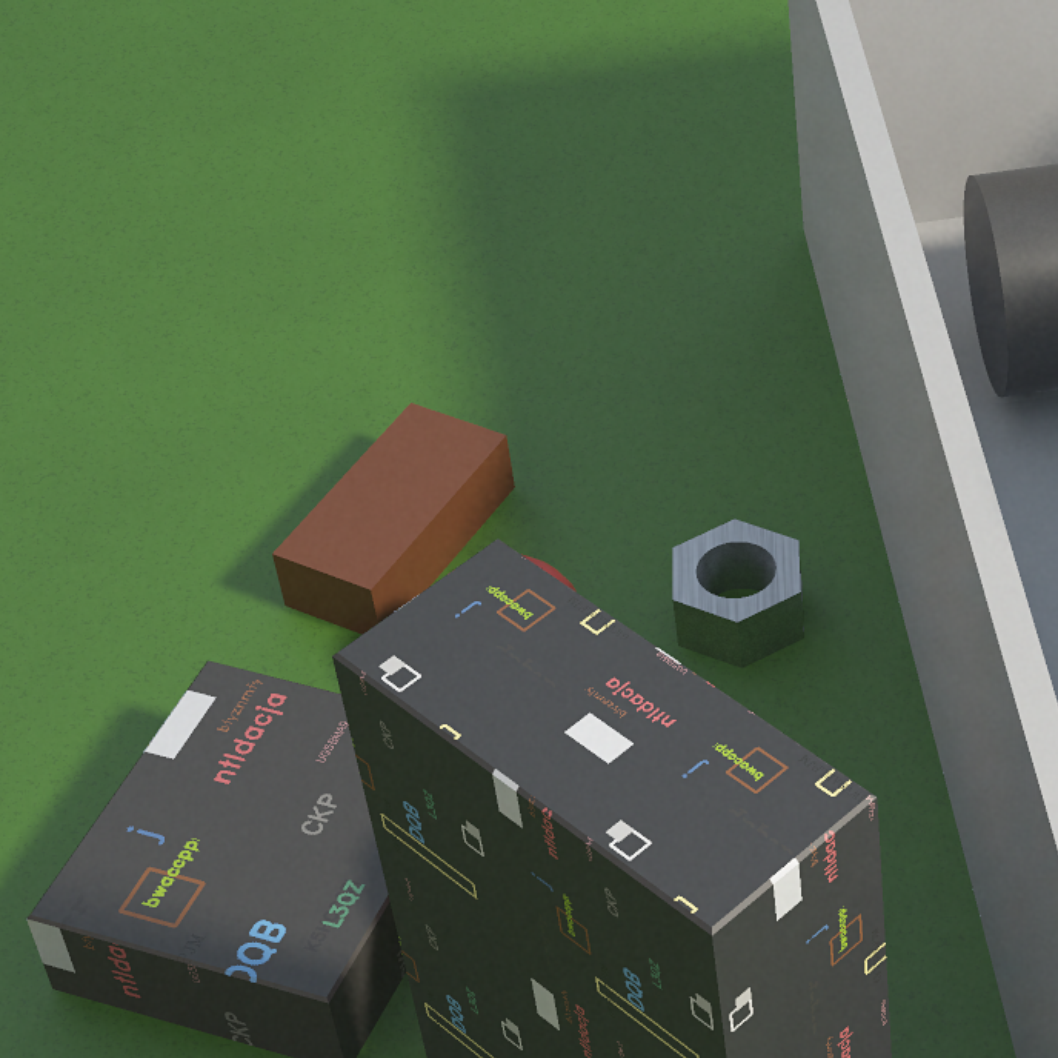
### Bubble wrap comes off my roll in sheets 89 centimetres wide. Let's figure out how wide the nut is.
~3.2 centimetres.

